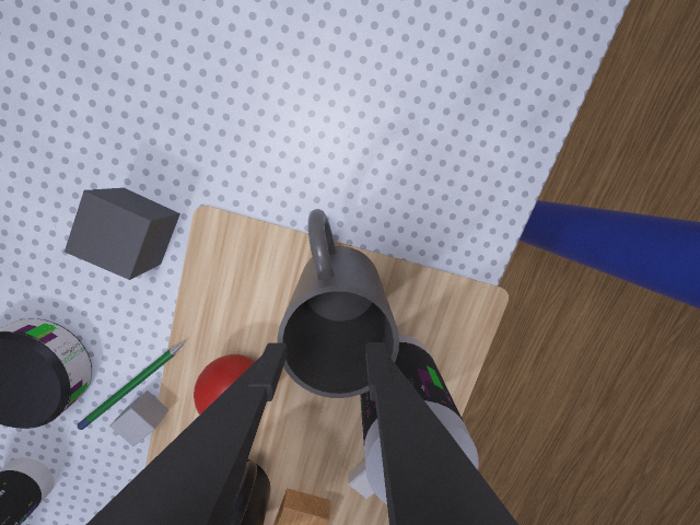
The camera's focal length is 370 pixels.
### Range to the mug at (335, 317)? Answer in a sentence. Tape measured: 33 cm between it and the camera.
The distance between the lens and the mug at (335, 317) is 33 cm.

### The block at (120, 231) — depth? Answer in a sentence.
The distance from the camera to the block at (120, 231) is 26.6 cm.

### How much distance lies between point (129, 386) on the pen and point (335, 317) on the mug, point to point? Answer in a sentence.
The Euclidean distance from point (129, 386) on the pen to point (335, 317) on the mug measures 20 cm.

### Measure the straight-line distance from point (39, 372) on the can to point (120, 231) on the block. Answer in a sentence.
In the real scene, point (39, 372) on the can and point (120, 231) on the block are separated by 14.9 cm, point to point.

